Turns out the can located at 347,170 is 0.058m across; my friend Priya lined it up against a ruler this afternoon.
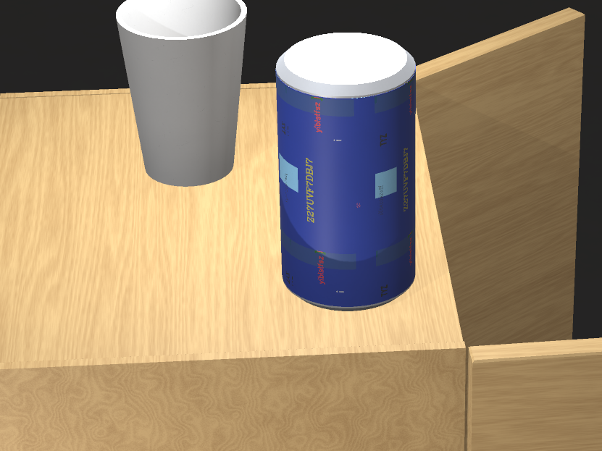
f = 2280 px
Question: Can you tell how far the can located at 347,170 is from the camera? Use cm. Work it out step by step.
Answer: Real size = 5.8 cm, as given
Opposite edges: (279, 171), (415, 171)
Size in pixels = 415 - 279 = 136 px
Distance from the camera = focal length · real size / size in pixels = 2280 · 5.8 / 136 = 97.2 cm
